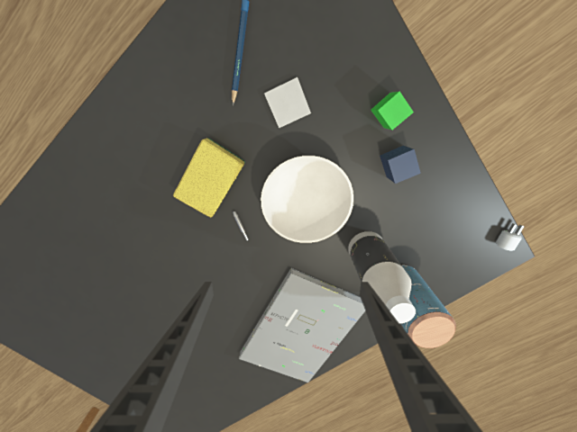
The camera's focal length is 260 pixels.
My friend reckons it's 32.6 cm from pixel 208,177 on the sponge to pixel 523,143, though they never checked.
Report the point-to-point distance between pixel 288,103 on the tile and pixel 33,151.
142 cm

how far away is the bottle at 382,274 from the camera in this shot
33.7 cm

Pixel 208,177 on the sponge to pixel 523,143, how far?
143.4 cm

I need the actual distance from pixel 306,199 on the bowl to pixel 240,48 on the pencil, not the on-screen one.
22.1 cm

